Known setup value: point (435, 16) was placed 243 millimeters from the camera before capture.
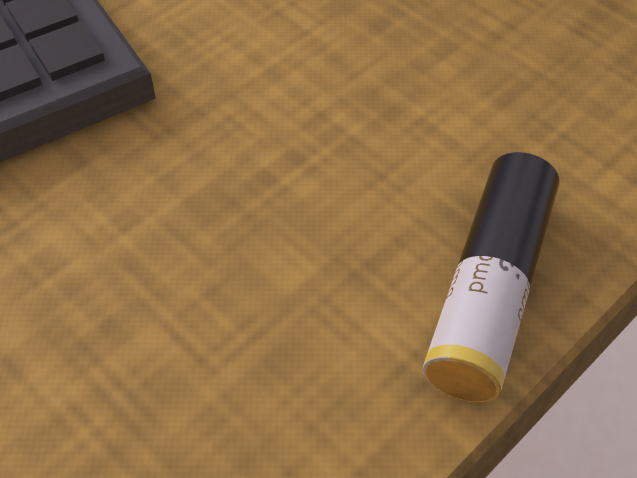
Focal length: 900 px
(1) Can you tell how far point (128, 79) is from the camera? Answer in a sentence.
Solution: That's 214 millimeters.
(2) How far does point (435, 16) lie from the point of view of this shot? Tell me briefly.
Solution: Depth: 243 millimeters.
